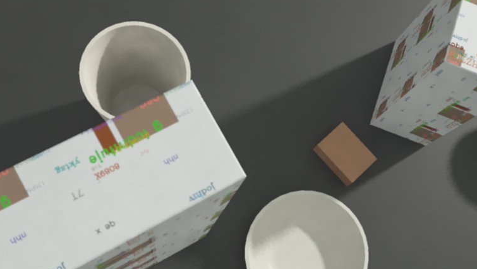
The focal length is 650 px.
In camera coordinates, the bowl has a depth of 591 mm.
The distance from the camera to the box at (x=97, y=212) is 286 mm.
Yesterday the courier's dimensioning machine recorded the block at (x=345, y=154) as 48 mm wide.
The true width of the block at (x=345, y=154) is 48 mm.
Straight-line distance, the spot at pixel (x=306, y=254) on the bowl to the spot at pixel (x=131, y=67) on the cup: 229 mm.
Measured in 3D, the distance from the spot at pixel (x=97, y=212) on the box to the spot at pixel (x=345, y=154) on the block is 351 mm.
